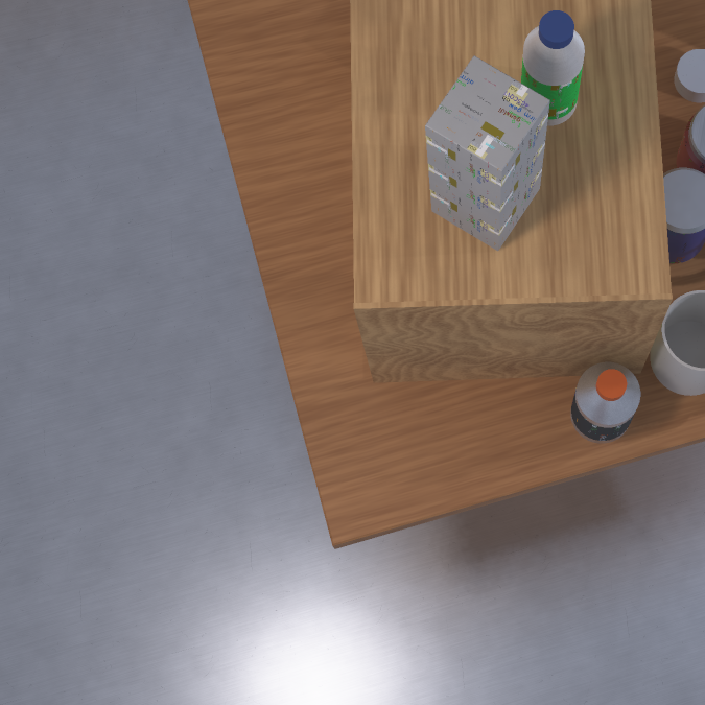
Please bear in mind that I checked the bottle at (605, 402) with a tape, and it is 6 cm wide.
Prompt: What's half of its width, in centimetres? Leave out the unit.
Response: 3

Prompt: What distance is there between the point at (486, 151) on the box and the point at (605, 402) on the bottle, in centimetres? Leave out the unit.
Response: 38

